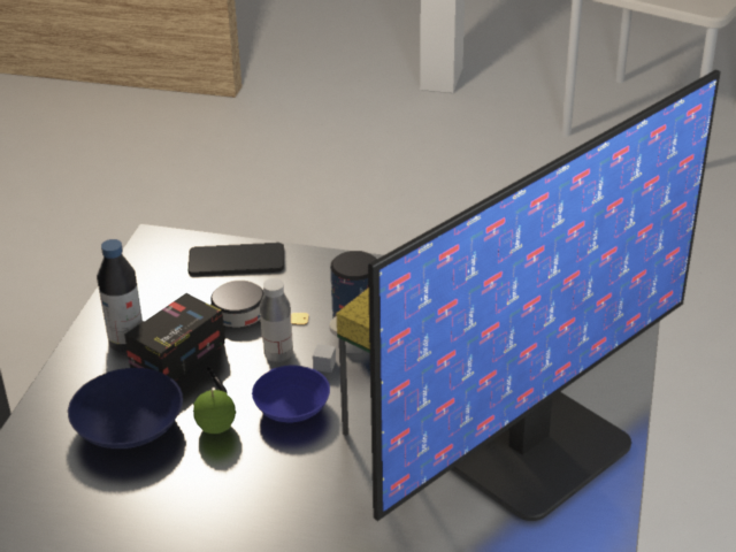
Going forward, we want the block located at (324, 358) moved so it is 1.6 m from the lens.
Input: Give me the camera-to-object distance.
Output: 1.89 m.
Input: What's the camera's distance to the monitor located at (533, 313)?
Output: 1.59 m.
